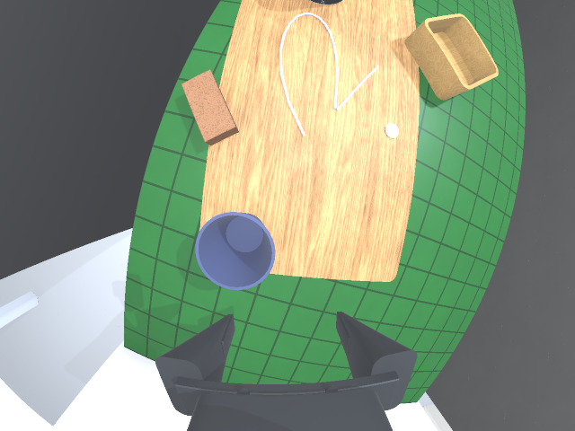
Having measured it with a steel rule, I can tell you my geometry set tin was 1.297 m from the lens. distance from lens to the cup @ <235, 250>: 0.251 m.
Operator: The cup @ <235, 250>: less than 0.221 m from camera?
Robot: No
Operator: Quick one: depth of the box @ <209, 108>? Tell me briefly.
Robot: 0.211 m.
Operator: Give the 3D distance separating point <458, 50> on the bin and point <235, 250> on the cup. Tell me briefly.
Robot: It comes to 0.417 m.
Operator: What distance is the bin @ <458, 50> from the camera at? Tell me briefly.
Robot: It's 0.232 m away.
